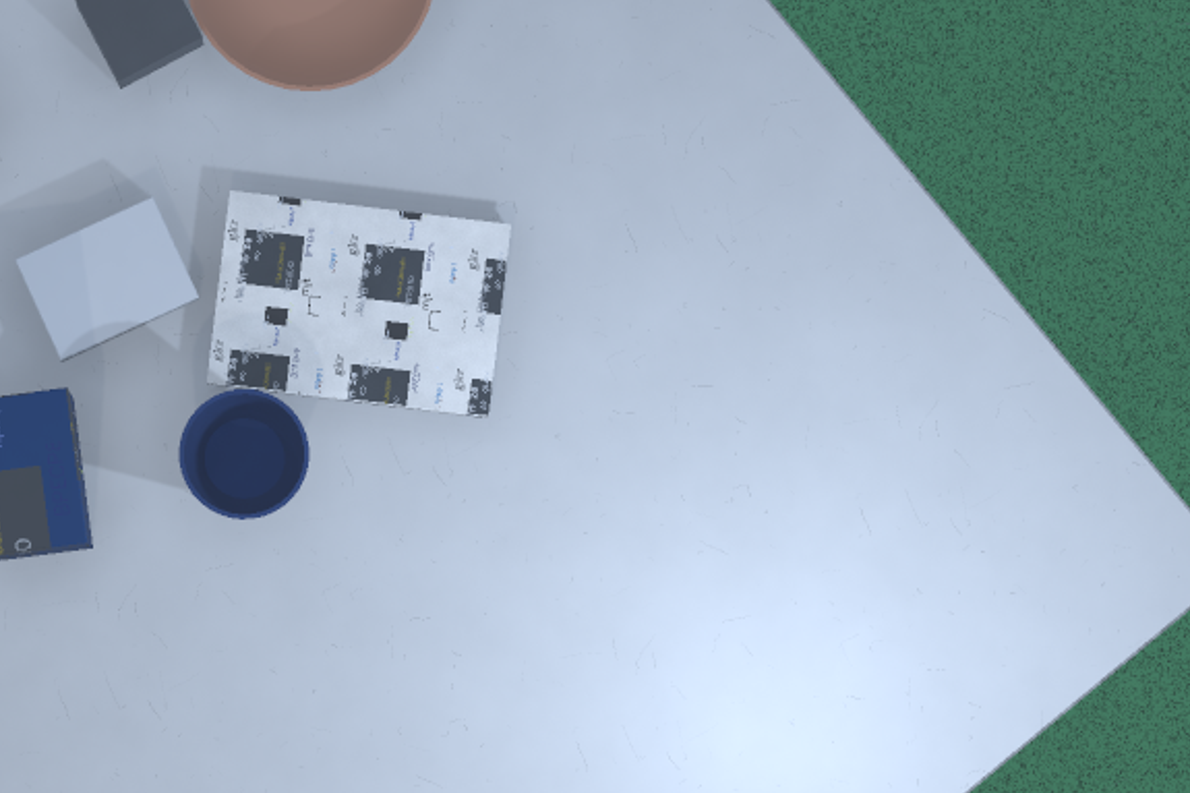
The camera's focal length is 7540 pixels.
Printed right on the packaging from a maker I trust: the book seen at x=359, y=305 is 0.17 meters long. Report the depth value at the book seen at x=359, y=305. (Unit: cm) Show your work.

Physical size = 17.0 cm (your figure)
Opposite edges: (218, 287), (497, 321)
Size in the image = √((497 - 218)² + (321 - 287)²) = 281 px
Depth = focal length · physical size / size in the image = 7540 · 17.0 / 281 = 456.2 cm
